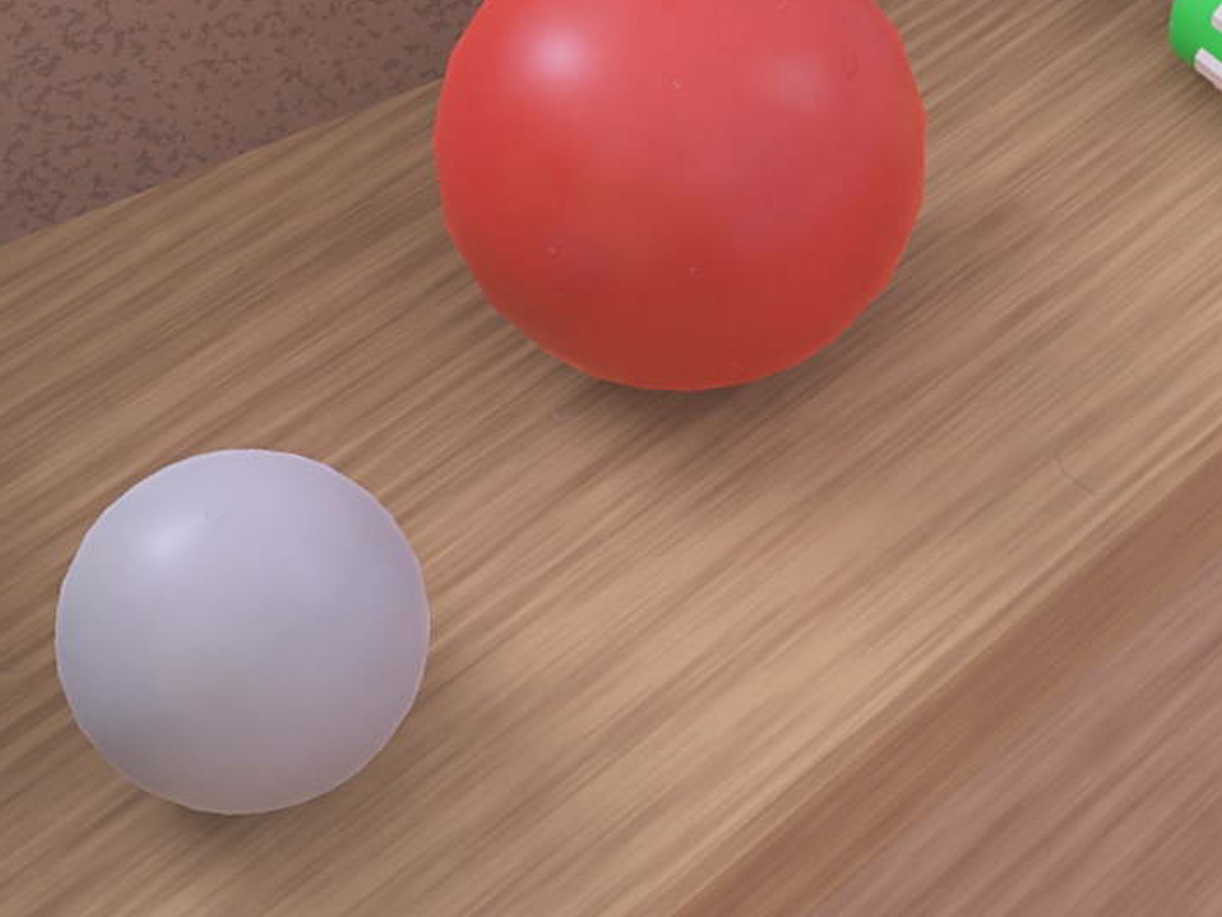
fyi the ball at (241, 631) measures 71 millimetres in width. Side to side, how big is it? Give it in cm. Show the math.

Actual span ≈ 7.1 cm, as given
No estimate is needed, so the answer is 7.1 cm.
